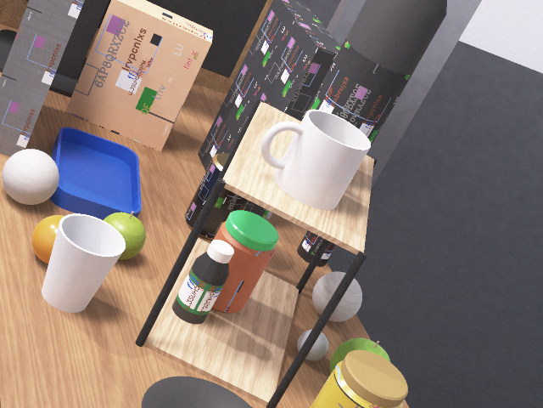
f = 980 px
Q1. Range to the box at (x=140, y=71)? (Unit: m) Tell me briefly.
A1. About 1.514 m.

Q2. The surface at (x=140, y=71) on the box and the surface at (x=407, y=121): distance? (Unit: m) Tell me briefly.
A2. About 1.915 m.

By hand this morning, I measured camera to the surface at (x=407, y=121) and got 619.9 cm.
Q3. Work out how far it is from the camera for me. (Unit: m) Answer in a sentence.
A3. That's given as 6.199 m.

